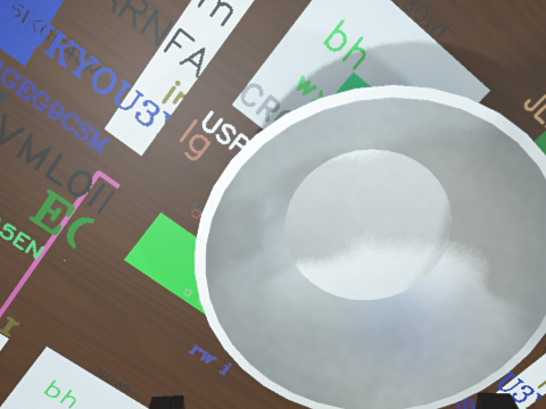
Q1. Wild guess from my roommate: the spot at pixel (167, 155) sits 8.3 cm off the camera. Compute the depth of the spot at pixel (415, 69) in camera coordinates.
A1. 16.4 cm.

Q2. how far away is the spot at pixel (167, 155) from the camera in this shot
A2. 17.9 cm.

